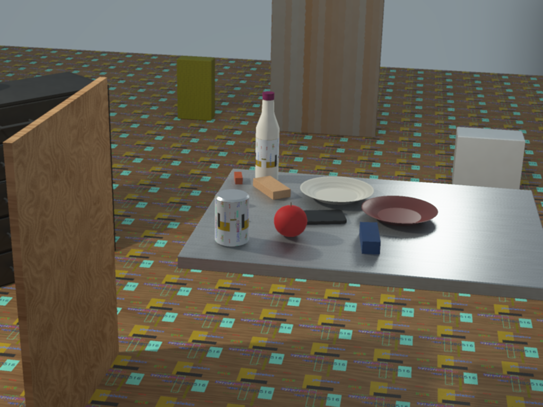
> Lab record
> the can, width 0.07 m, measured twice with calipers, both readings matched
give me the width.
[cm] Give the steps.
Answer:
True size = 7.0 cm, as given
No estimate is needed, so the answer is 7.0 cm.
